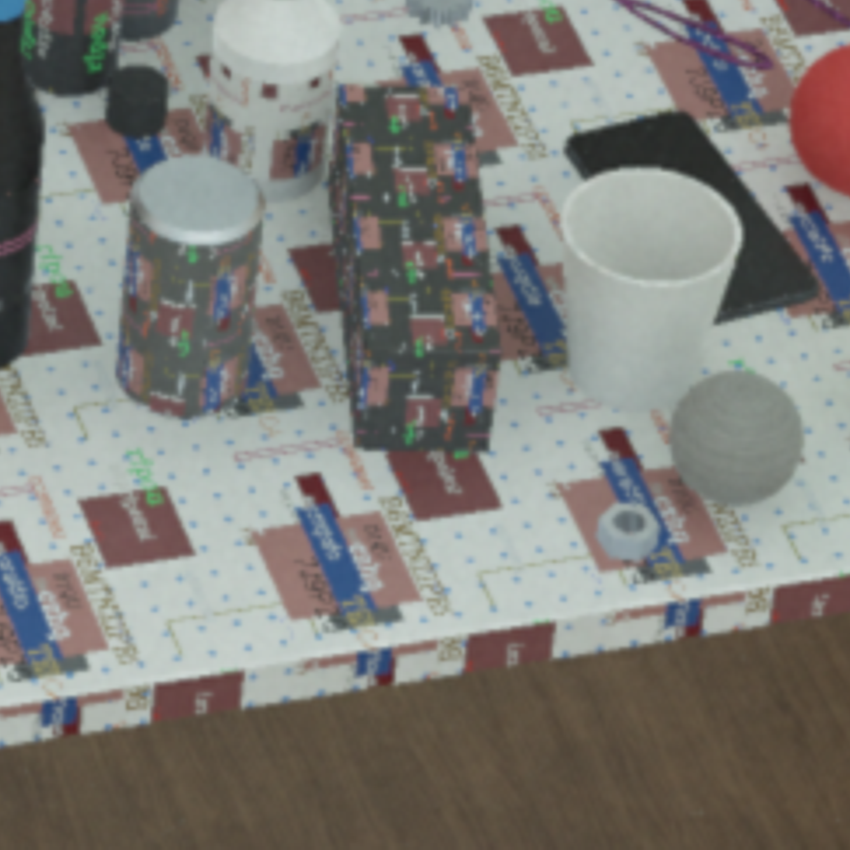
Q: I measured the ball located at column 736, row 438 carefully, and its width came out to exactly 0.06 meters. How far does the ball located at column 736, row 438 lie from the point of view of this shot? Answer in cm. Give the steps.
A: Physical size ≈ 6.0 cm, as given
Endpoints: (669, 438), (802, 438)
Apparent size = 802 − 669 = 133 px
Focal length ≈ 8180 px
Distance = focal length × physical size ÷ apparent size = 8180 × 6.0 ÷ 133 = 369.0 cm
